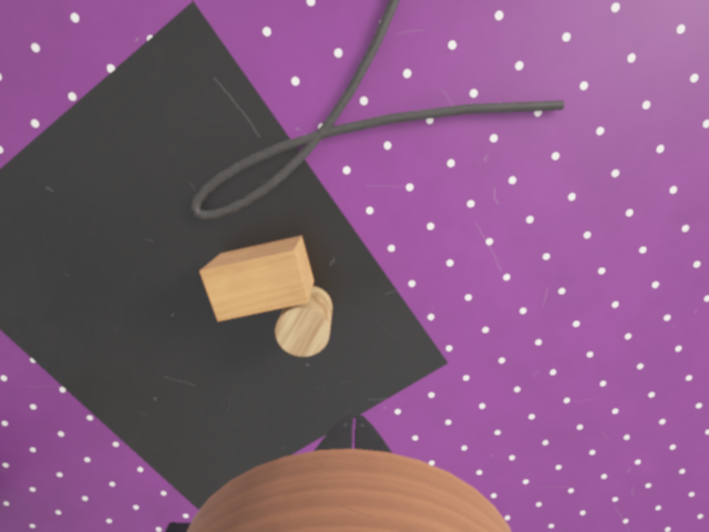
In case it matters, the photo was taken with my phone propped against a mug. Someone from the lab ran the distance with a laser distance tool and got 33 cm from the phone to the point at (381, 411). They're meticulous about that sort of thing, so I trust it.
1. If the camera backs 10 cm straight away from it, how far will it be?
43 cm
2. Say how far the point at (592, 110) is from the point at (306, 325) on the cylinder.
around 24.6 cm
